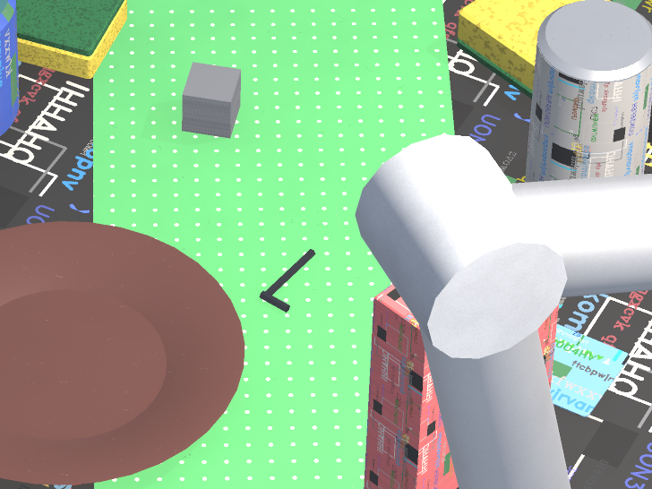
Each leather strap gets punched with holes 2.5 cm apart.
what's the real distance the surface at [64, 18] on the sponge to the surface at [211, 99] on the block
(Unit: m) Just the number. 0.11
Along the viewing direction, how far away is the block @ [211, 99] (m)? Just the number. 2.35
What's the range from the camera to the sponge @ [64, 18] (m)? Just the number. 2.4
